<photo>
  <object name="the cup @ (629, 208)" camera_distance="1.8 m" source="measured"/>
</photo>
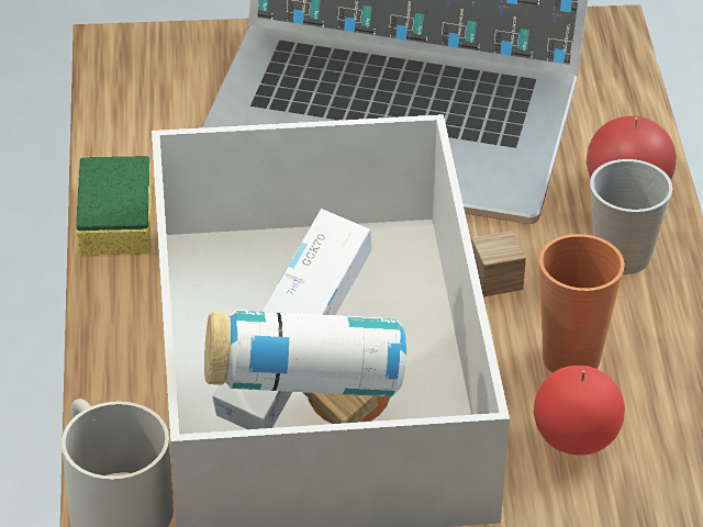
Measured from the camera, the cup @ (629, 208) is 1.8 m away.
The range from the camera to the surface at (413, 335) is 1.73 m.
